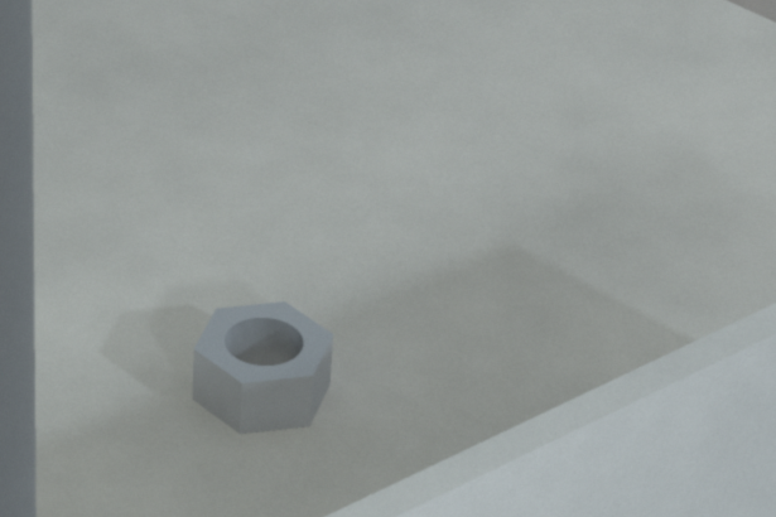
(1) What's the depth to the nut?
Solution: Estimated at 0.605 m.
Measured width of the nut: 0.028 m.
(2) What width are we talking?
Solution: According to the information above, 0.028 m.
